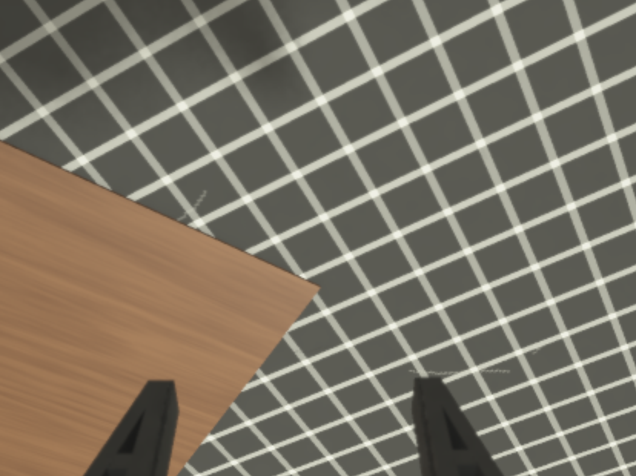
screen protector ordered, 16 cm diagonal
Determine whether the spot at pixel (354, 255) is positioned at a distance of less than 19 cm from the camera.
Yes

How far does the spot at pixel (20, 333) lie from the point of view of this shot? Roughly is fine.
Around 17 cm

